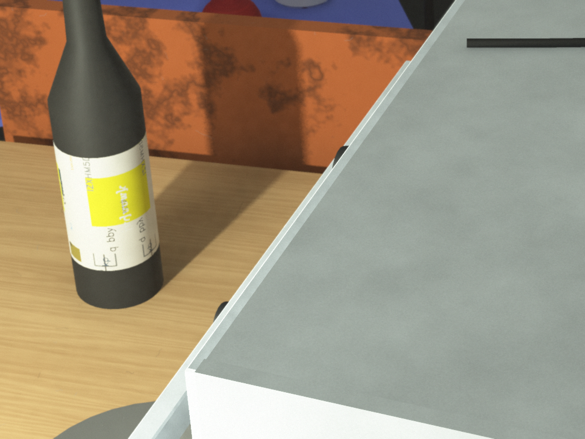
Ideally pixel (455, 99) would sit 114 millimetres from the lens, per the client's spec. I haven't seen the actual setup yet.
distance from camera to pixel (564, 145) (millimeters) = 780
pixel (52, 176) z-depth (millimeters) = 1679
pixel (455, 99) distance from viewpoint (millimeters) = 820
